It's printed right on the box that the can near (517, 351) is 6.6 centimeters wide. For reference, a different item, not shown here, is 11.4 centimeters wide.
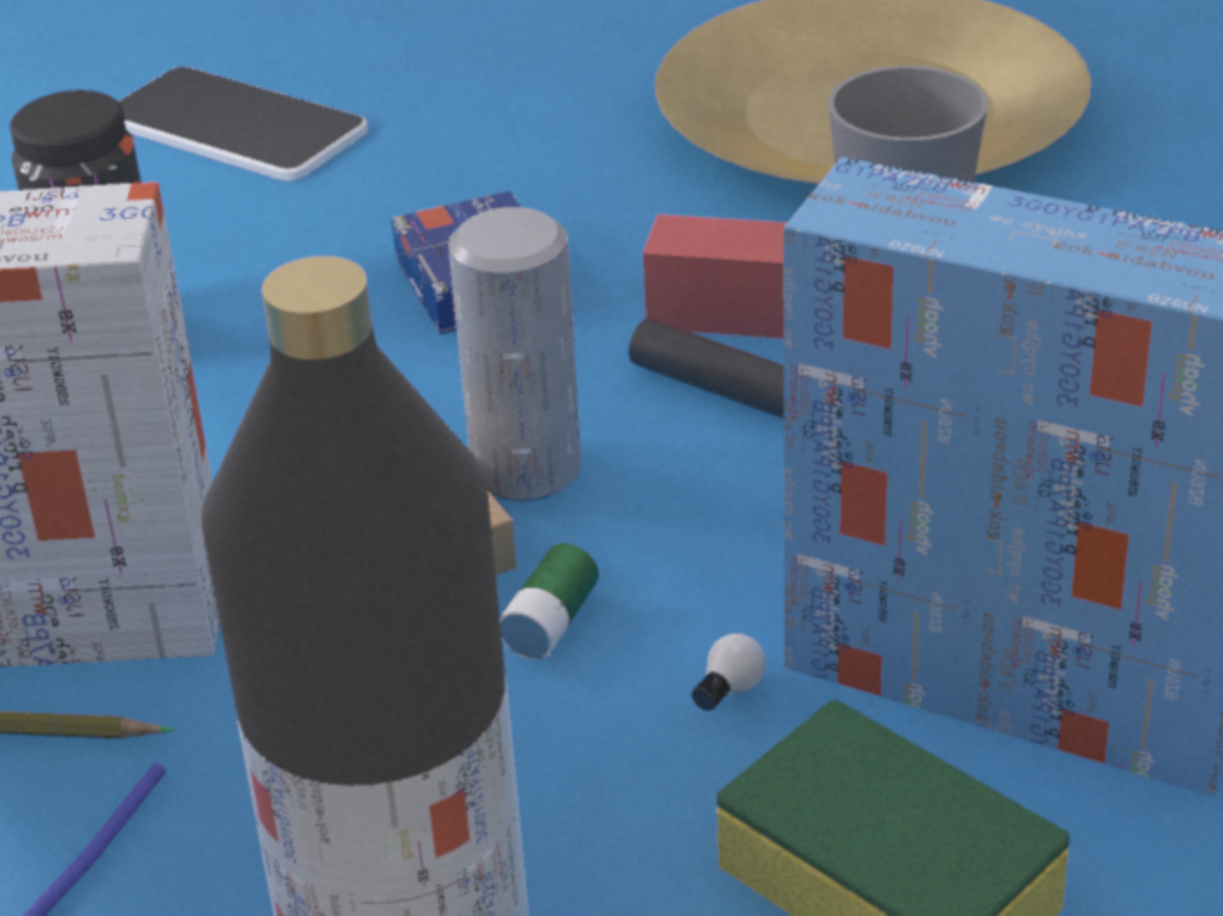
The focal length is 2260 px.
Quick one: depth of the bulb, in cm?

About 119 centimeters.

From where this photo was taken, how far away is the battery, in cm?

About 123.4 centimeters.

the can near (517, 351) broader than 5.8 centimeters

Yes.

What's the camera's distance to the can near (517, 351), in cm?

About 129.3 centimeters.

